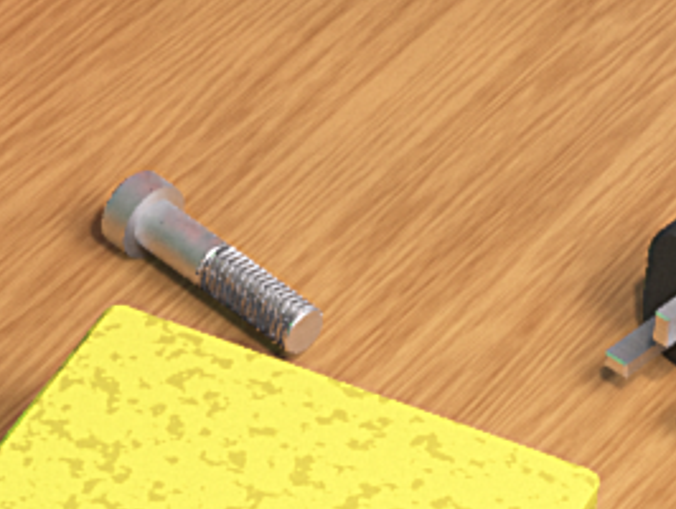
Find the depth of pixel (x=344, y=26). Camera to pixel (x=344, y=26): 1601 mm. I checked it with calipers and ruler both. The range from the camera to pixel (x=344, y=26) is 1601 mm.
